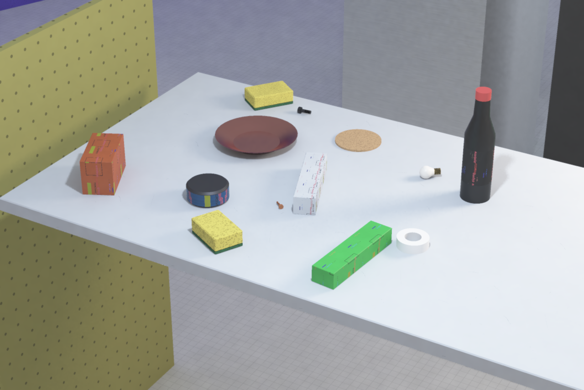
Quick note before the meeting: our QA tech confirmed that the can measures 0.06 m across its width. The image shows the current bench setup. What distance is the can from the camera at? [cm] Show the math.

Actual size = 6.0 cm, as given
Endpoints: (186, 190), (229, 190)
Size in pixels = 229 - 186 = 43 px
Focal length ≈ 1240 px
Distance from the camera = focal length * actual size / size in pixels = 1240 * 6.0 / 43 = 173.0 cm
